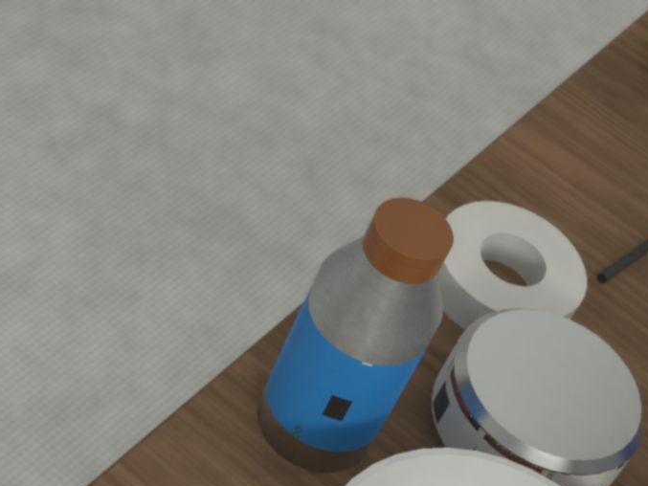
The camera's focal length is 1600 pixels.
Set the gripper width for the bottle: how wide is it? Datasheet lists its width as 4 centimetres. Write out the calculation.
Physical size = 4.0 cm, as given
Answer: 4.0 cm
